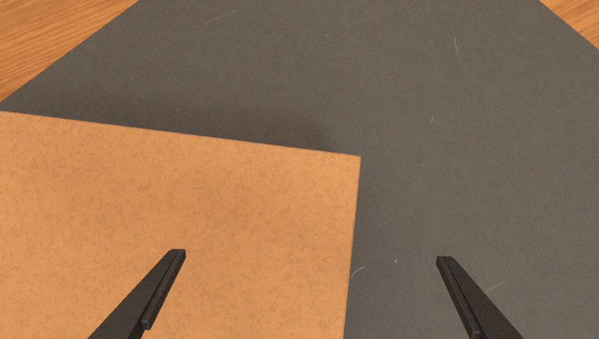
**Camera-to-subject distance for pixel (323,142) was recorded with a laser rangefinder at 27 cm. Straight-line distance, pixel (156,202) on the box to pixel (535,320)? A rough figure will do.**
~25 cm

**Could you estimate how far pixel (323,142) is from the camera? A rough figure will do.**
27 cm

